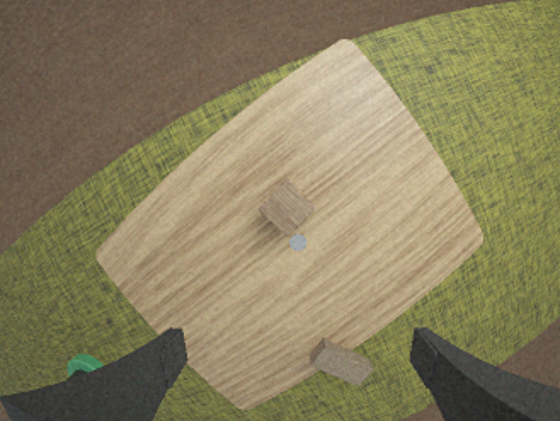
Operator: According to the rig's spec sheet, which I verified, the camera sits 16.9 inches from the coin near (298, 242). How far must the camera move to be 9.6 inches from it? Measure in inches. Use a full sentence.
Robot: That would be 7.3 inches.
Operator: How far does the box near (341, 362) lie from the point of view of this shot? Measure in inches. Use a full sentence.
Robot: Along the camera's viewing axis, the box near (341, 362) is 16.6 inches out.
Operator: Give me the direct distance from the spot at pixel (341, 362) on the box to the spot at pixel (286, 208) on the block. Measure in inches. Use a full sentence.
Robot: The distance from the spot at pixel (341, 362) on the box to the spot at pixel (286, 208) on the block is 10.5 inches.
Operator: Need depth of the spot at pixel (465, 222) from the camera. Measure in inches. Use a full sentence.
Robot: The depth of the spot at pixel (465, 222) is 16.5 inches.
